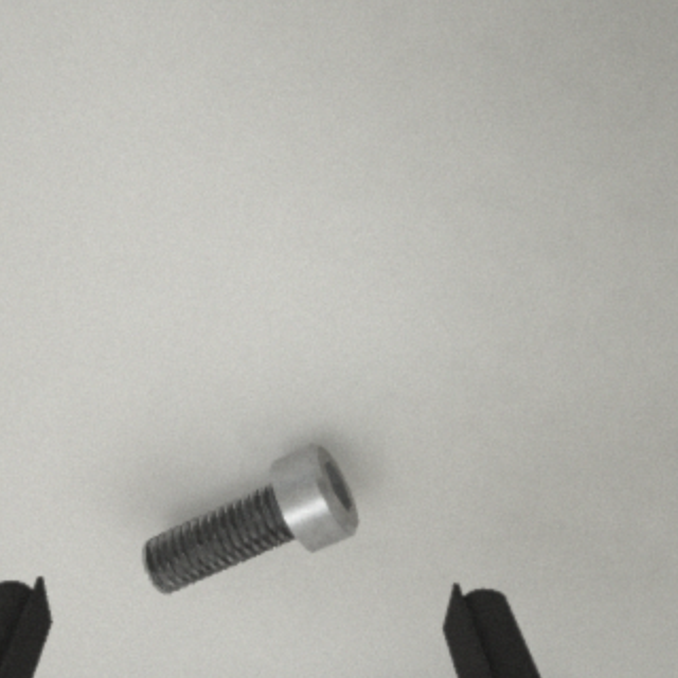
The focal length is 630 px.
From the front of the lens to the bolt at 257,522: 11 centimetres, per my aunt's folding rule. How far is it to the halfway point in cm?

That would be 5.5 centimetres.

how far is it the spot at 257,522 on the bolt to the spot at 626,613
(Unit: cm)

Straight line: 9.3 centimetres.

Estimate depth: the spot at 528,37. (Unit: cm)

That's 9.4 centimetres.

